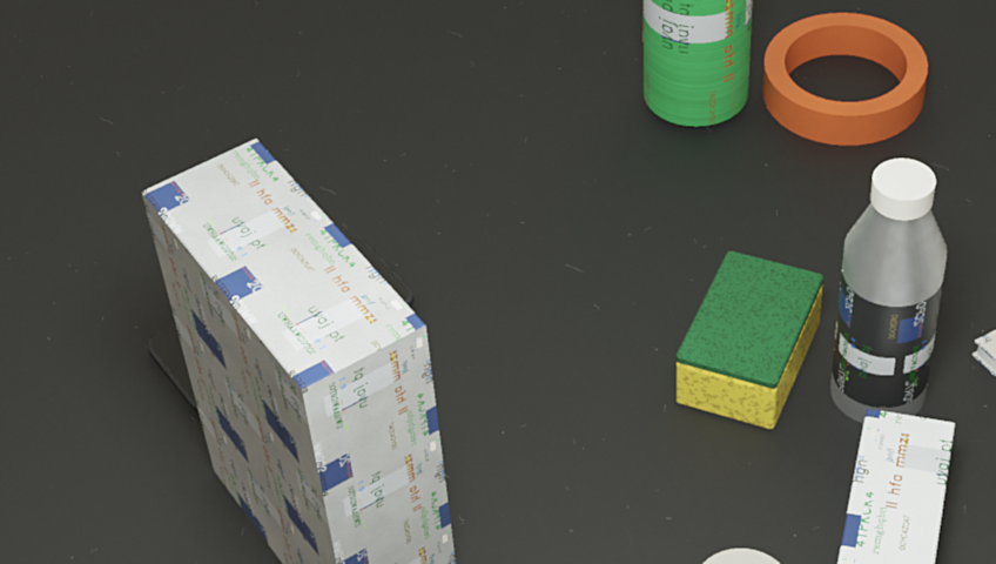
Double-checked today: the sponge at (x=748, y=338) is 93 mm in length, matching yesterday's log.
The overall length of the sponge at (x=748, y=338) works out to 93 mm.
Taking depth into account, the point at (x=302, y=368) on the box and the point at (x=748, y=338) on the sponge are 309 mm apart.
